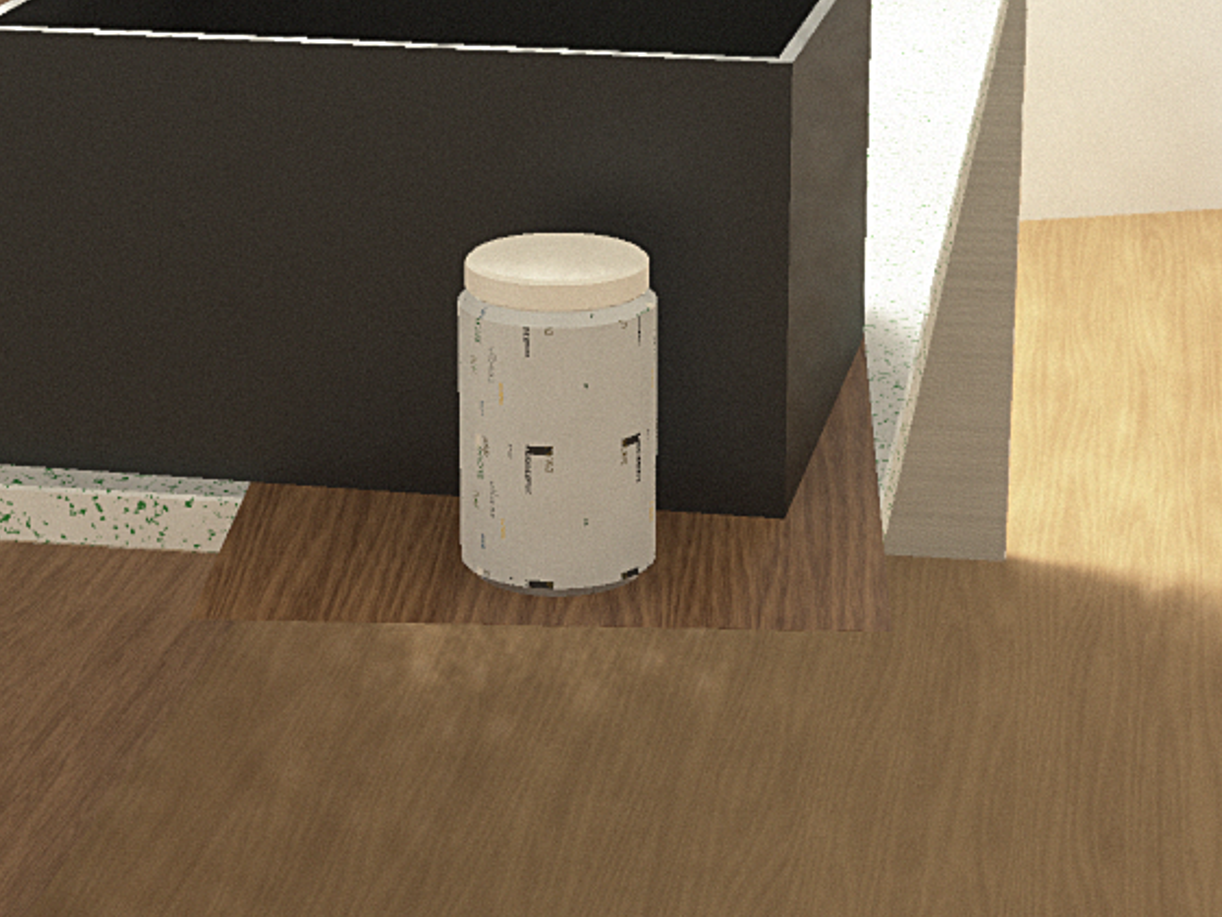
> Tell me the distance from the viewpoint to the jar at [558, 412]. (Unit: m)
Somewhere near 1.43 m.
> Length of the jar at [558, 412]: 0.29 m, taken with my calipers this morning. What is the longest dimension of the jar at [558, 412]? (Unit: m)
It's 0.29 m long.
